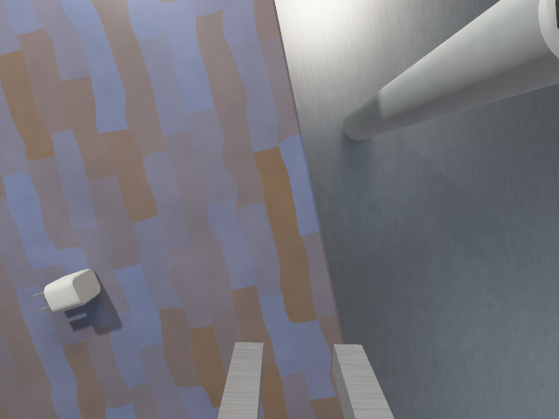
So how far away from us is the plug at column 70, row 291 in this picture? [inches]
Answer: 9.5 inches.
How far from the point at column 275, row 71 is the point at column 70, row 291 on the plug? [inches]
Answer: 9.2 inches.
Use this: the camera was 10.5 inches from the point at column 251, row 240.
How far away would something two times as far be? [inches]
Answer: 21 inches.
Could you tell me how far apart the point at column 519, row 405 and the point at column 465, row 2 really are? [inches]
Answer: 51 inches.
